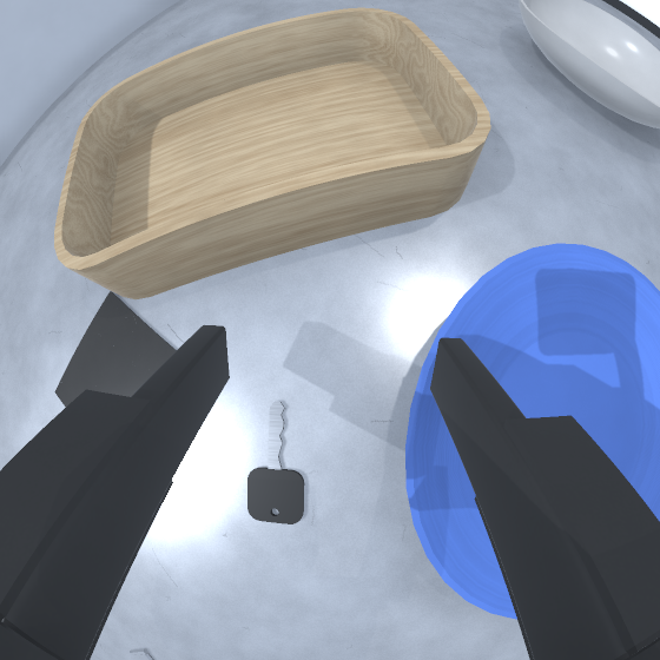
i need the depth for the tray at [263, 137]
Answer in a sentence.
That's 18.7 cm.
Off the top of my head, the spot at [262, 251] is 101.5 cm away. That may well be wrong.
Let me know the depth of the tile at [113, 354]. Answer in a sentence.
I'd estimate 16.5 cm.
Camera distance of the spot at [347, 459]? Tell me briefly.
About 14.6 cm from the camera.
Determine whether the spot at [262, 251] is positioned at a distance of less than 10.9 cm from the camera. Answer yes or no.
No.
